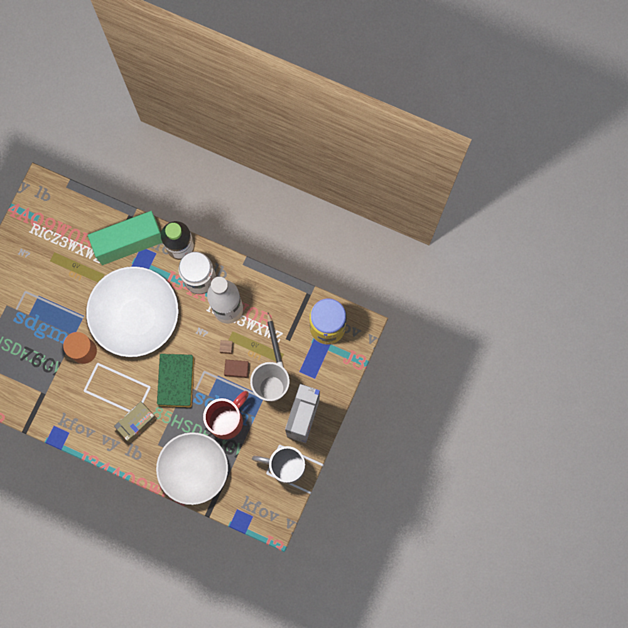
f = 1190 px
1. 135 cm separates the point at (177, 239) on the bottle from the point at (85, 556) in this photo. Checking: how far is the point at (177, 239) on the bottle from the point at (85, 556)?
135 cm
